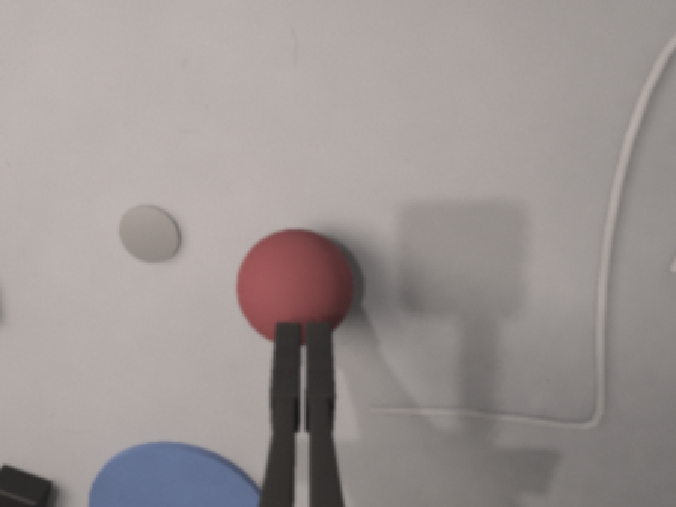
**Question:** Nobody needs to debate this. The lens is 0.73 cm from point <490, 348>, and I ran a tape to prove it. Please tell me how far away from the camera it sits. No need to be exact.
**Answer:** I think there's been a mix-up: it looks like 19 cm, not 0.73 cm.

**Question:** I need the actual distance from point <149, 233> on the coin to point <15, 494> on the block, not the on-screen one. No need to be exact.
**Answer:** 15 cm

